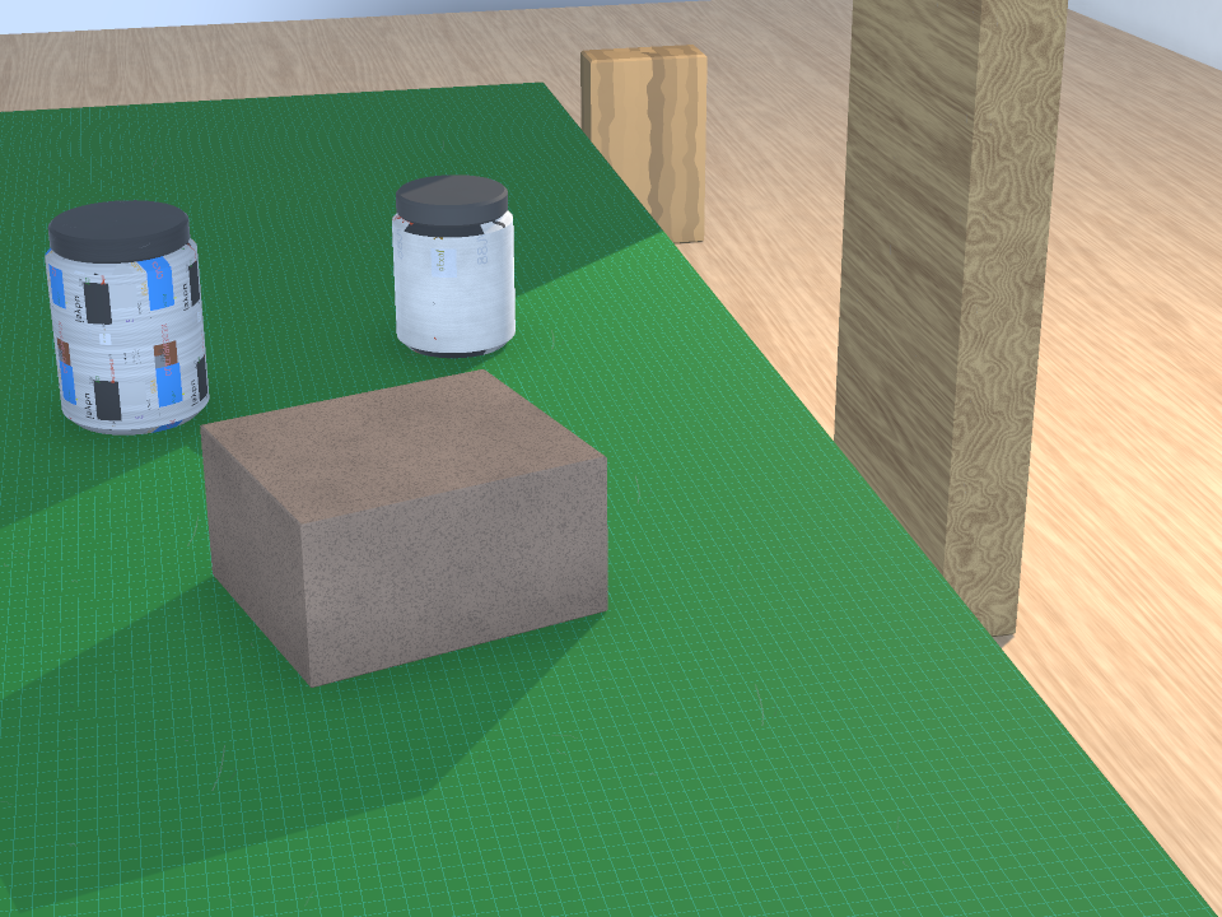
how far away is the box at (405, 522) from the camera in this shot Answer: 1.017 m
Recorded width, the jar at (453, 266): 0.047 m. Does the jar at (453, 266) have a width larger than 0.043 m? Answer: yep
